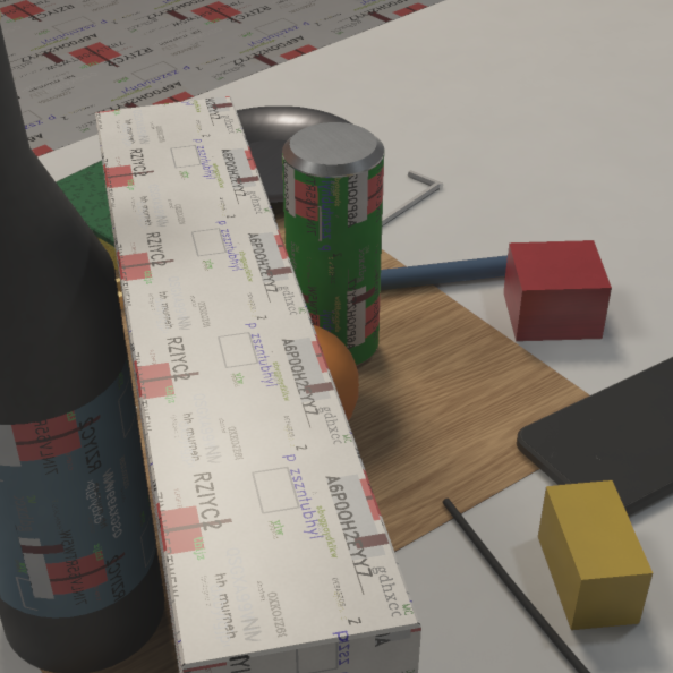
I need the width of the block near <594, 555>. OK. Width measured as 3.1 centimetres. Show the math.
Real size ≈ 3.1 cm (from the question)
No estimate is needed, so the answer is 3.1 cm.
